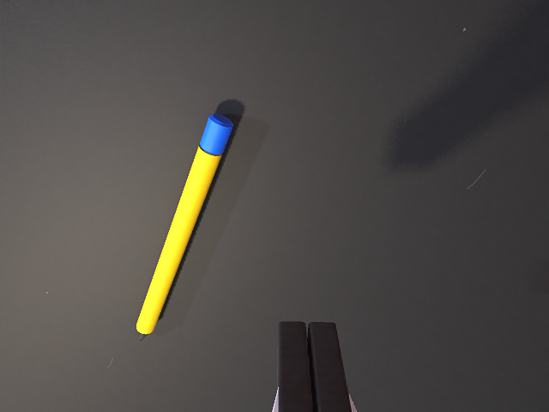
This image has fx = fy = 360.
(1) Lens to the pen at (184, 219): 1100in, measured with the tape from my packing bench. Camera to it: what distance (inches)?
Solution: 1100in can't be right. It looks like about 5.7in.
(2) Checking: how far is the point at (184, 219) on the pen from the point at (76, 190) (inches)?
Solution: 1.9in
